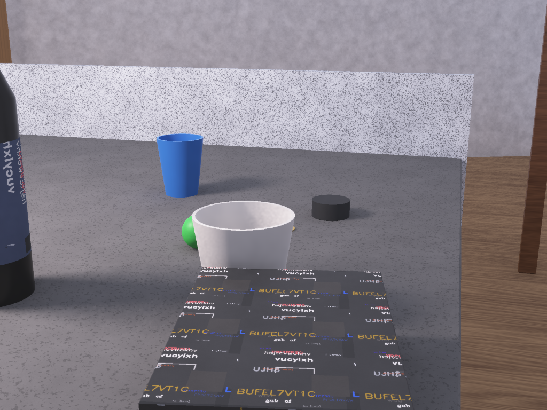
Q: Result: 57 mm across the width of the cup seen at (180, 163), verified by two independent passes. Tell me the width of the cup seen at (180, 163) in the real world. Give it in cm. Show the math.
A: Actual size ≈ 5.7 cm, as given
There's nothing to calculate: the width is 5.7 cm.
